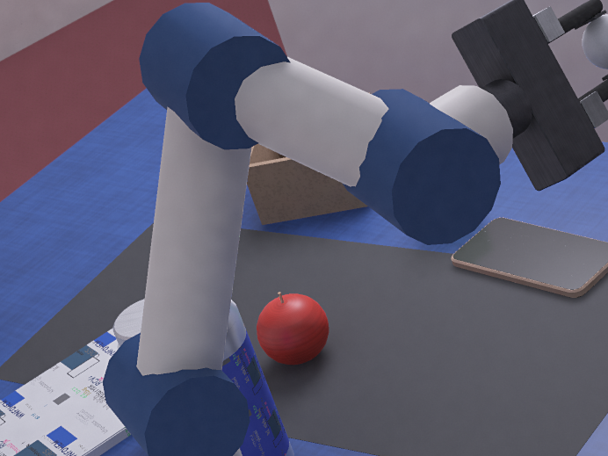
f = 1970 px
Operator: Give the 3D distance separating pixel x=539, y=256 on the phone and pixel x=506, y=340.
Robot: The distance is about 0.11 meters.
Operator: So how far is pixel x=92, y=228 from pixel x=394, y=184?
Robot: 0.87 meters or so.
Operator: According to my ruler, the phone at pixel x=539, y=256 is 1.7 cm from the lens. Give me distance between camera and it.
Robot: About 1.71 meters, going by the photo. Is 1.7 cm a typo?
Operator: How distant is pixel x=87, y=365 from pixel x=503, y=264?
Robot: roughly 0.39 meters
